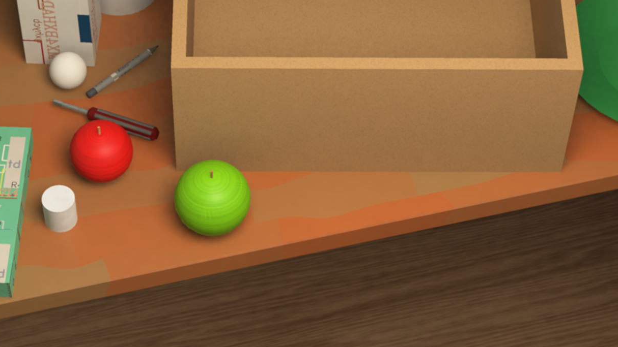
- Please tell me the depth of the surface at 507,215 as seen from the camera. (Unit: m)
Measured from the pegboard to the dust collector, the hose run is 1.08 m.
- 3.03 m
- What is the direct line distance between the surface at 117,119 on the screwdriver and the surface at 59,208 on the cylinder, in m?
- 0.14 m
